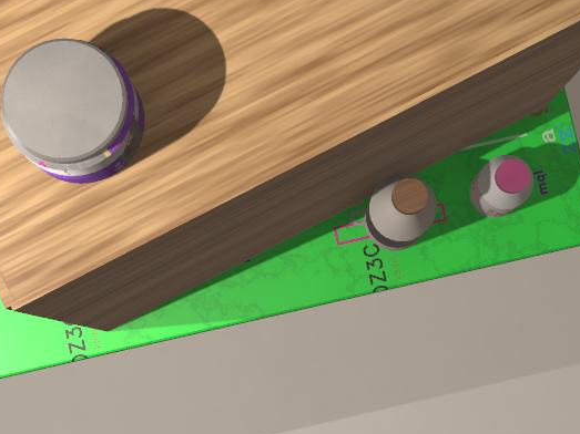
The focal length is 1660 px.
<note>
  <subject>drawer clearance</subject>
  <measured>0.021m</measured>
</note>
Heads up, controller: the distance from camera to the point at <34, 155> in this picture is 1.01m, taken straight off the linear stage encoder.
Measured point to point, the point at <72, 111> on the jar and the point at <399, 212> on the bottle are 0.48m apart.
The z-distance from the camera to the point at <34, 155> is 1.01m.
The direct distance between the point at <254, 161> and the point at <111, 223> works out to 0.1m.
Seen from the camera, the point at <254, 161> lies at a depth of 1.1m.
